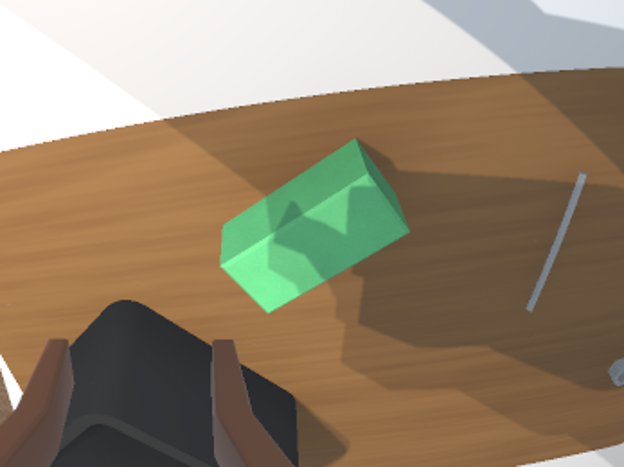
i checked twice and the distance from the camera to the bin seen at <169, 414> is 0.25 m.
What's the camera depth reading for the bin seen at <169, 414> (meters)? 0.25 m.
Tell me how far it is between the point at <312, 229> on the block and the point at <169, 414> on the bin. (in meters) Around 0.104 m.
